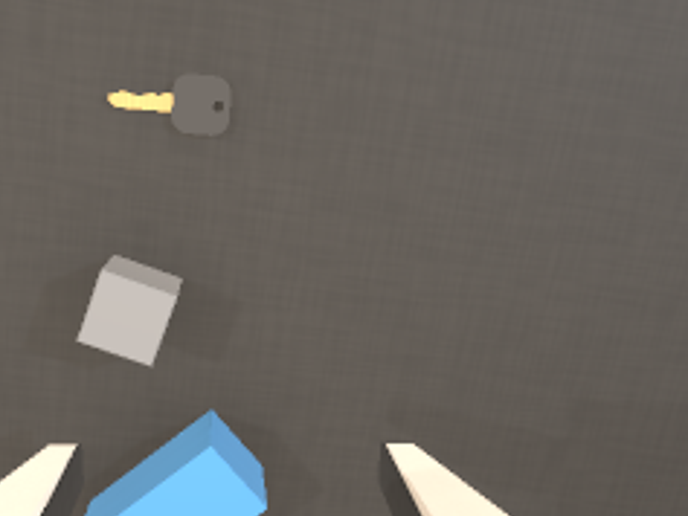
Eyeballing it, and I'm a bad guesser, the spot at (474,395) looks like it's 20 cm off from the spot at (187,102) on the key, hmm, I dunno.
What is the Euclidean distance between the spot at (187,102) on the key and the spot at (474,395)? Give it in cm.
17.5
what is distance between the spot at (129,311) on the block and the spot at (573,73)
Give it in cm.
19.5
